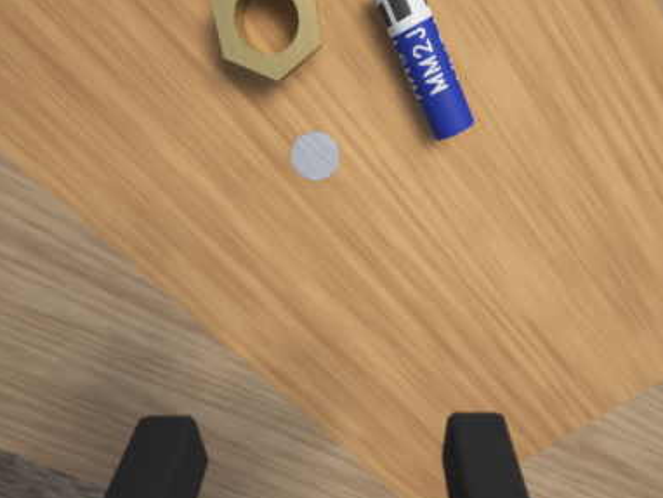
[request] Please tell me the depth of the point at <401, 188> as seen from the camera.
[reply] 0.216 m or so.
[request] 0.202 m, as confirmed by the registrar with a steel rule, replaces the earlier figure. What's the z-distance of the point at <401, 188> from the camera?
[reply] 0.202 m, as you mentioned.
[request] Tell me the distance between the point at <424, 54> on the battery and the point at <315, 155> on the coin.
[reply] 0.06 m
